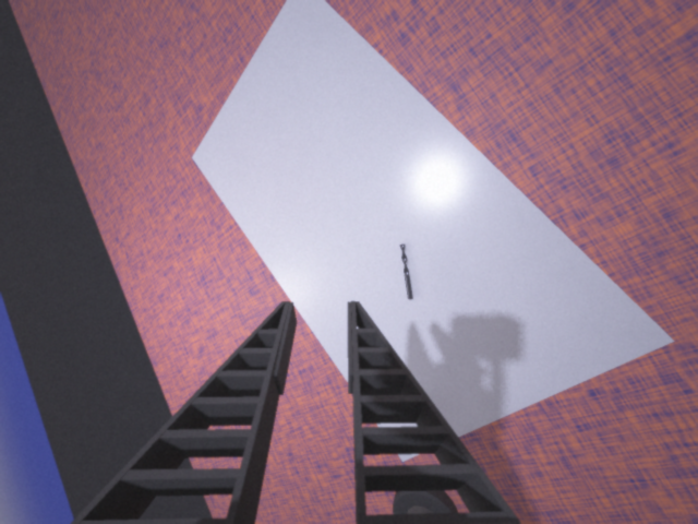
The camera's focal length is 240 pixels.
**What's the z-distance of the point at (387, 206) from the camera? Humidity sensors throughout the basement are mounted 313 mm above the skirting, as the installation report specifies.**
340 mm

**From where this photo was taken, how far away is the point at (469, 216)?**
301 mm

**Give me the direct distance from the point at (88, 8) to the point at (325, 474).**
1147 mm

